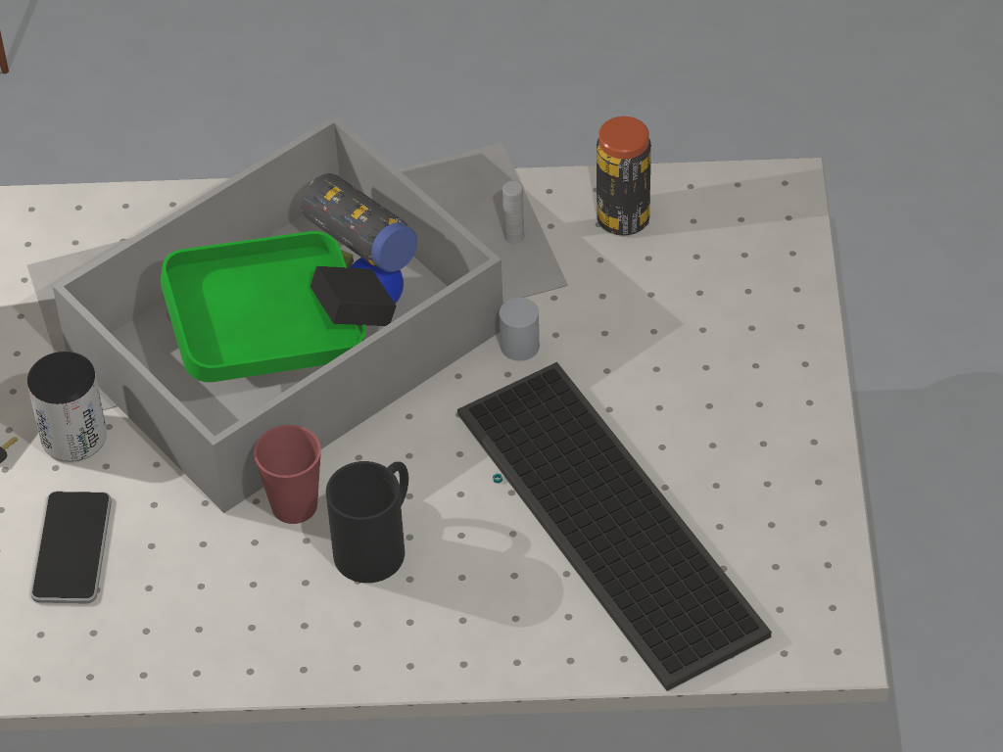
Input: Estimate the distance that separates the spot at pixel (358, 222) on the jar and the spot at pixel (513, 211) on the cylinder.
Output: 0.2 m
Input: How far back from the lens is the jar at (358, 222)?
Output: 3.43 m
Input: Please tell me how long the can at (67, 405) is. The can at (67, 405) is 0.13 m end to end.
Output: 0.13 m
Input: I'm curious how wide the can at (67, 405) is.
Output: 0.08 m
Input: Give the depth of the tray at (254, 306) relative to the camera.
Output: 3.52 m
